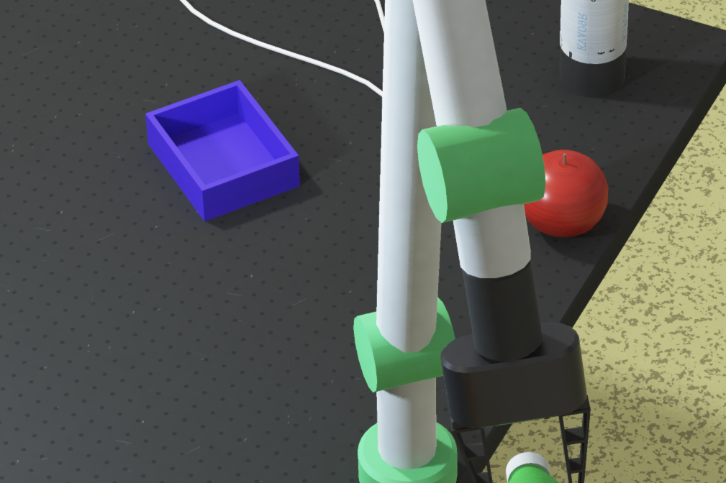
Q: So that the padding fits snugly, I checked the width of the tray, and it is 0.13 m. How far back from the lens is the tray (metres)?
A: 3.49 m.
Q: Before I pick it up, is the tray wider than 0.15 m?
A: no
